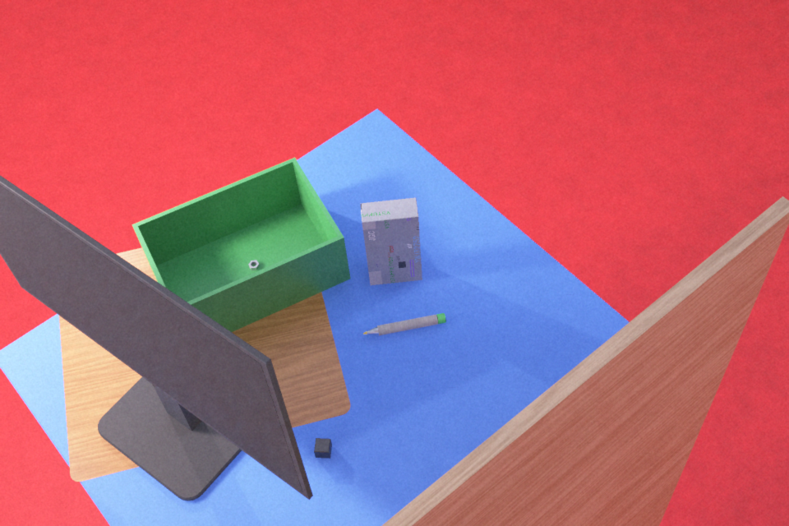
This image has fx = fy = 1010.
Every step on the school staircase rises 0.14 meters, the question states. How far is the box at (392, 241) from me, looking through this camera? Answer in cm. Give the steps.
True size ≈ 9.0 cm
Opposite edges: (365, 244), (419, 238)
Size in pixels = √((419 - 365)² + (244 - 238)²) = 54 px
Distance from the camera = focal length × true size / size in pixels = 1010 × 9.0 / 54 = 168.3 cm
